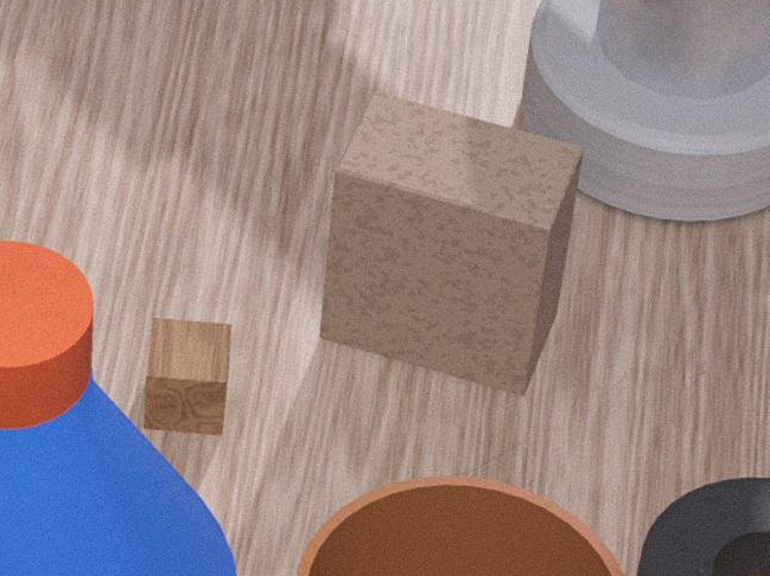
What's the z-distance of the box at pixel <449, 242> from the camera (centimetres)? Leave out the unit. 101.1
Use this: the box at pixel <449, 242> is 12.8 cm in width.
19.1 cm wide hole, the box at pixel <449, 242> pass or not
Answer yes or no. yes
